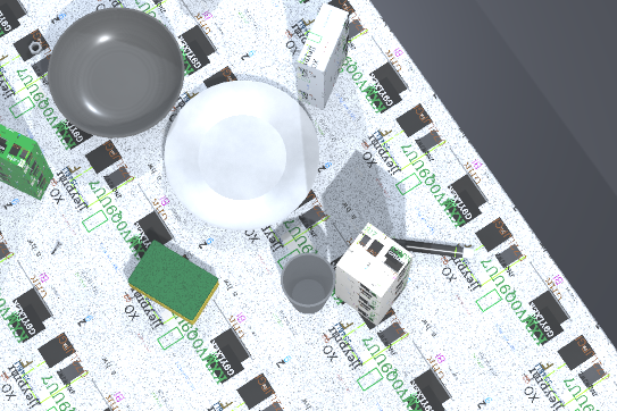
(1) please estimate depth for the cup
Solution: Approx. 2.82 m.
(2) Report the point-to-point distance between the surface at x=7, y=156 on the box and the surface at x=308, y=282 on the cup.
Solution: Approx. 0.44 m.
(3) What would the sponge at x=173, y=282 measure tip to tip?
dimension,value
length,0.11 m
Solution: 0.11 m.
